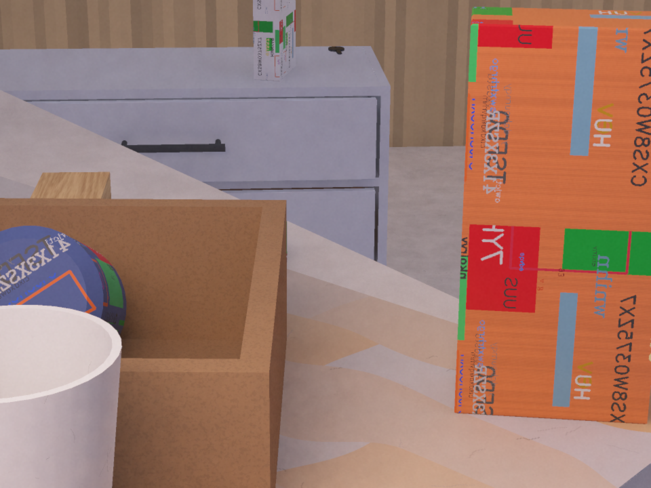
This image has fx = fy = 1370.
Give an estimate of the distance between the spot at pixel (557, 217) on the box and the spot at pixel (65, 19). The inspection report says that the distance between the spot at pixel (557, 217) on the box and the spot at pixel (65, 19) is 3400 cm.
3400 cm can't be right. It looks like about 3420 mm.
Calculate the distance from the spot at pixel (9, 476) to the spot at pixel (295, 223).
Close to 1533 mm.
